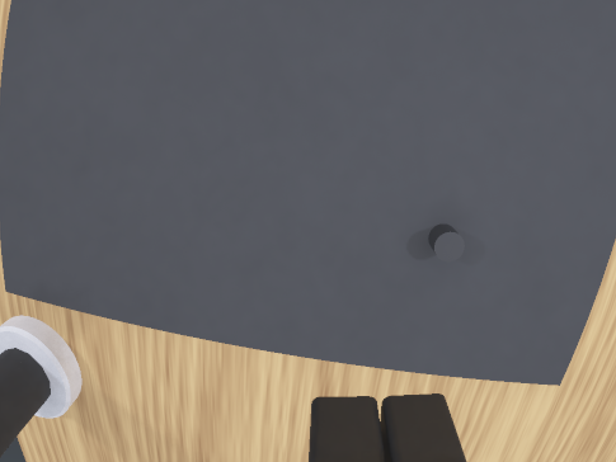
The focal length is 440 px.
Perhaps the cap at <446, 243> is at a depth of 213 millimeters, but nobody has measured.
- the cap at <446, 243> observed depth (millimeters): 246
